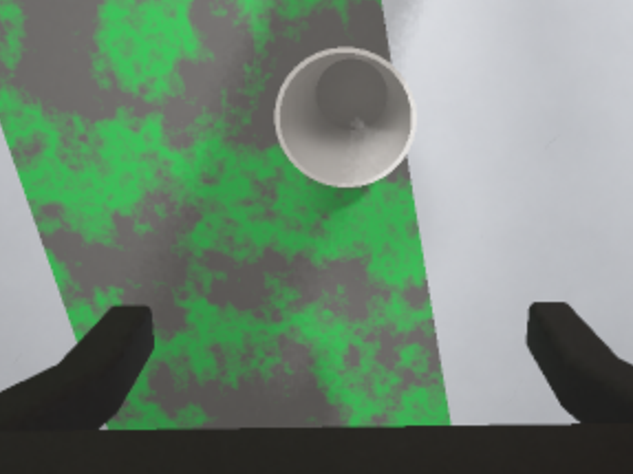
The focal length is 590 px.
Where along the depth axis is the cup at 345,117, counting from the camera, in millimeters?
458 millimetres.
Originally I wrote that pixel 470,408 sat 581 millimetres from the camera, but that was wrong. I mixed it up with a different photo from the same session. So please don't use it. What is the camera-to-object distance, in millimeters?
556 millimetres.
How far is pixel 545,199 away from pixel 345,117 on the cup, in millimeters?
177 millimetres.
